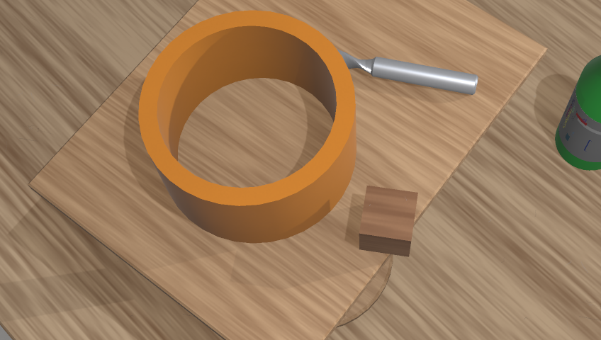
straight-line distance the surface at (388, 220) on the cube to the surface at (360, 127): 6 centimetres
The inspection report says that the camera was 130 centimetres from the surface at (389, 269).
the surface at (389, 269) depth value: 130 centimetres
